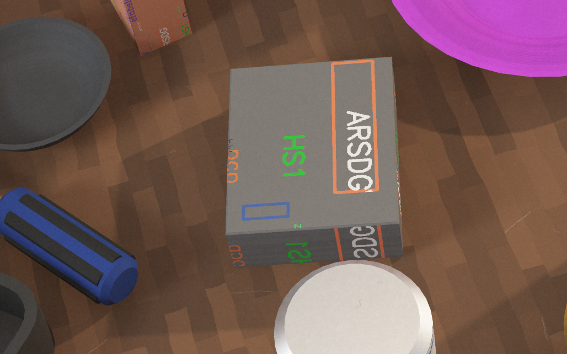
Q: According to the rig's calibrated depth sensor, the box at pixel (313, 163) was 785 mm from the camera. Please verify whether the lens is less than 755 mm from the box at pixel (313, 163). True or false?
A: false
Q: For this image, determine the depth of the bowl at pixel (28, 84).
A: roughly 873 mm
